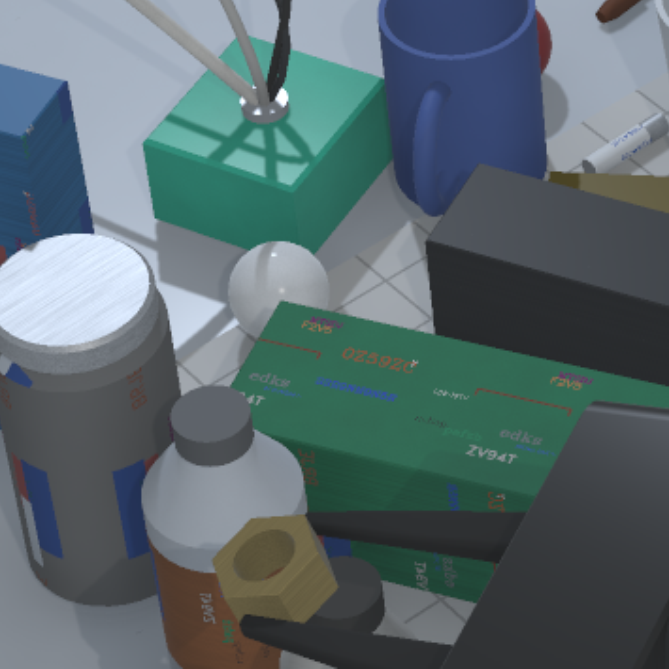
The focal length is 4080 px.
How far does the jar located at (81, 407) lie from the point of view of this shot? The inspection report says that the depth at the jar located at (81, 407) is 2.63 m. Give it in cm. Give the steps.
Distance from the camera = 263.0 cm, as given
Answer: 263.0 cm
